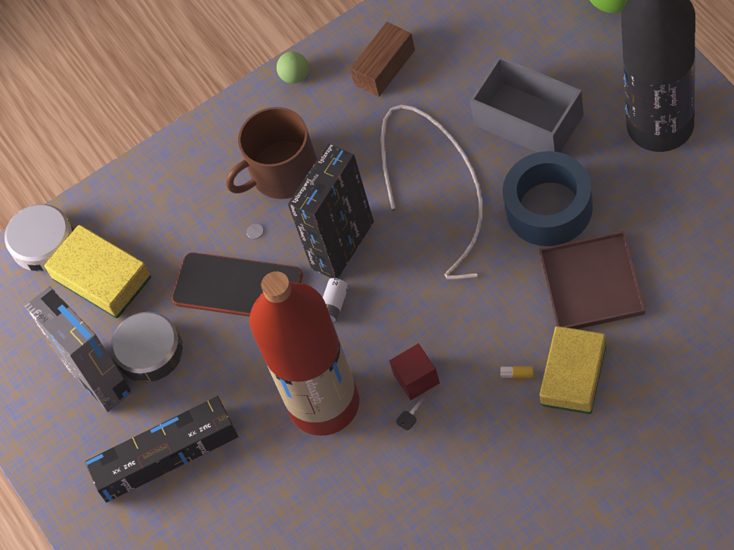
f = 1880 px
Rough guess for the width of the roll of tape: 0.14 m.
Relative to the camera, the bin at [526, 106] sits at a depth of 2.47 m.
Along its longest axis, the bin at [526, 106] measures 0.14 m.
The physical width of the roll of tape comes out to 0.11 m.
